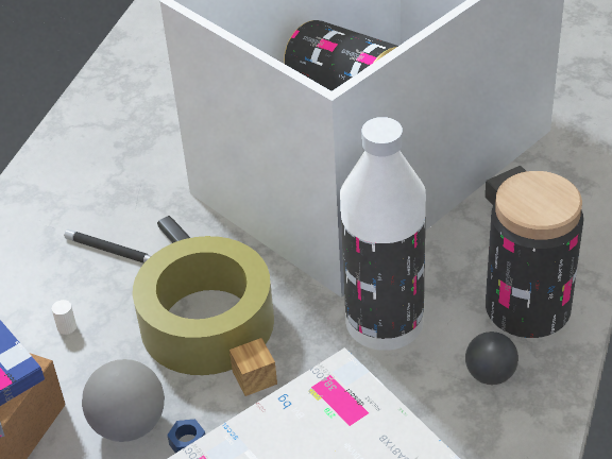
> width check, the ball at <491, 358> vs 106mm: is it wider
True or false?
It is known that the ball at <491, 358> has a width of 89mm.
false
